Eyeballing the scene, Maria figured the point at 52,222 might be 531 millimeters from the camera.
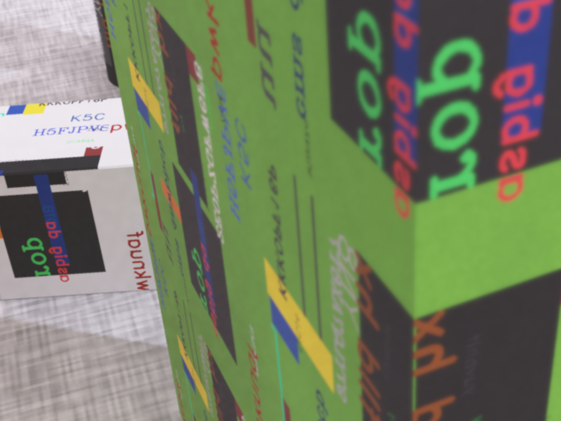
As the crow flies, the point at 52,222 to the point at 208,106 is 255 millimeters.
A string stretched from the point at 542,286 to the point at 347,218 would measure 30 millimeters.
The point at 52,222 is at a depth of 437 millimeters.
